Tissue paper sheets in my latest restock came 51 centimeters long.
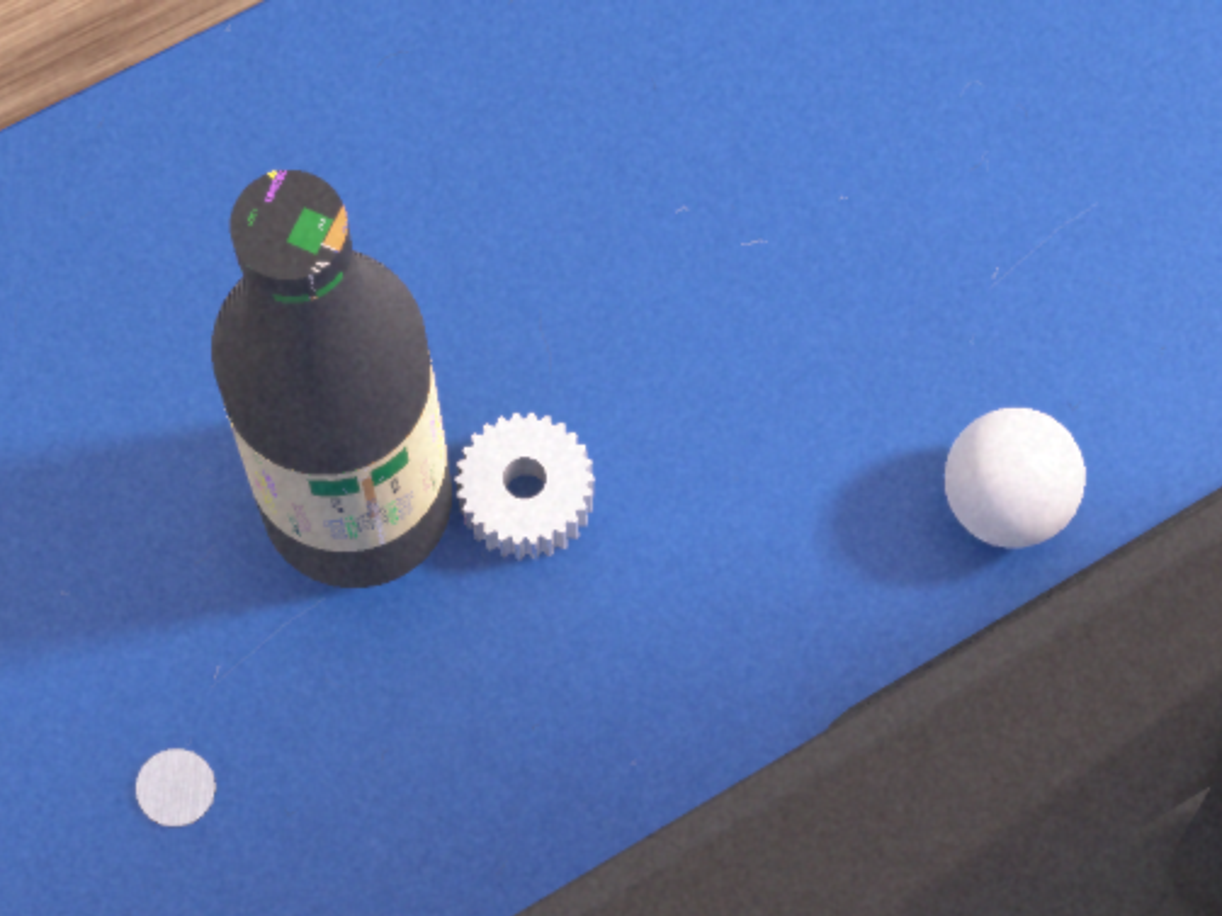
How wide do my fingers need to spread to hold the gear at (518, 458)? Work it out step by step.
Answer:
Distance ≈ 122.6 cm
Opposite edges: (457, 487), (591, 487)
Apparent span = 591 - 457 = 134 px
Focal length ≈ 4000 px
Physical span = distance · apparent span / focal length = 122.6 · 134 / 4000 = 4.1 cm
